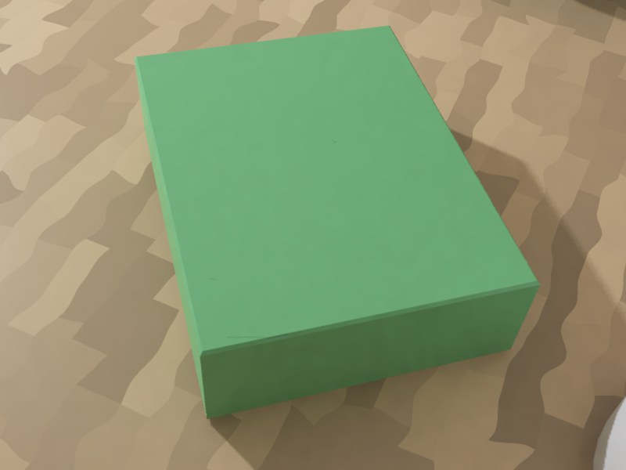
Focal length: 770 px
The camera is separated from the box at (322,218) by 20 cm.
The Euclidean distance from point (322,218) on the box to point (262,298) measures 3 cm.
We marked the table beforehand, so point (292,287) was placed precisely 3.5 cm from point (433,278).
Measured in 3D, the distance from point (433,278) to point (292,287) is 3.5 cm.
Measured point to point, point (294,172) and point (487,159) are 8.5 cm apart.
